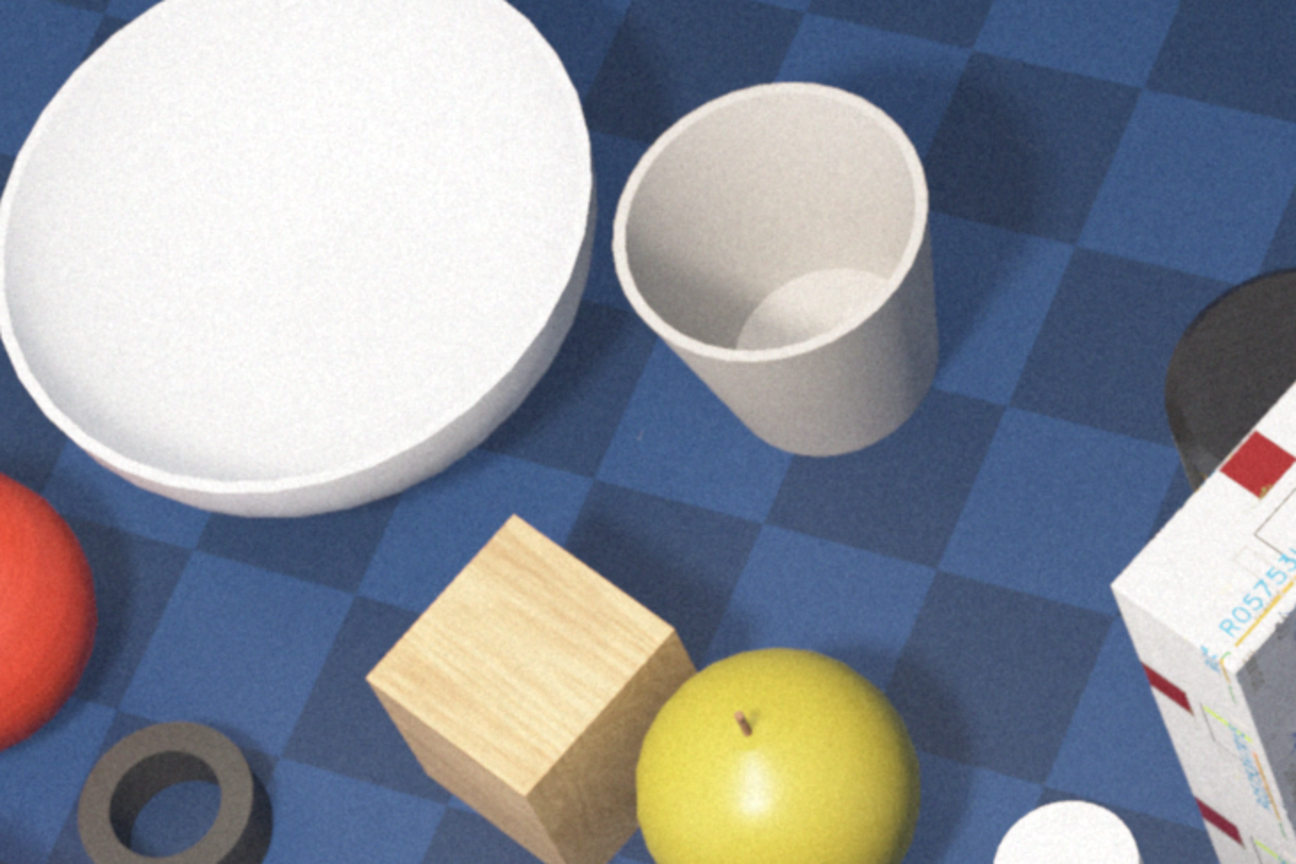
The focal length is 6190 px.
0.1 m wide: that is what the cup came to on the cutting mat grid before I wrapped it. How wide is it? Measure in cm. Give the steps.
Physical size = 10.0 cm (given)
No estimate is needed, so the answer is 10.0 cm.
